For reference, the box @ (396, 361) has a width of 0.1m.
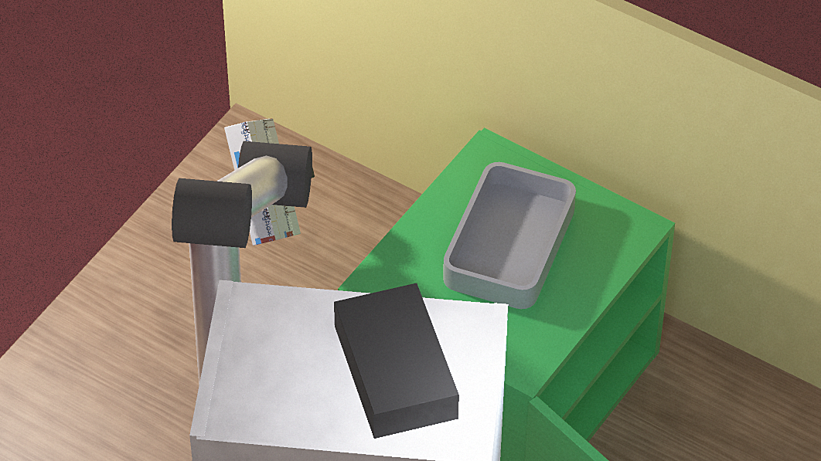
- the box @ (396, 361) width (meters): 0.1
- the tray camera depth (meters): 3.7
